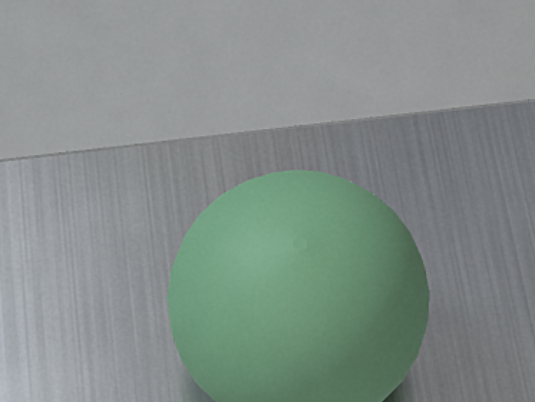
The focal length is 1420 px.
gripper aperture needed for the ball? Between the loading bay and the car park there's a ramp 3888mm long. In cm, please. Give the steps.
Distance from the camera: about 29.9 cm
Edges: (206, 208), (390, 393)
Span in the image = sqrt((390 - 206)^2 + (393 - 208)^2) = 261 px
Actual span = distance from the camera * span in the image / focal length = 29.9 * 261 / 1420 = 5.5 cm
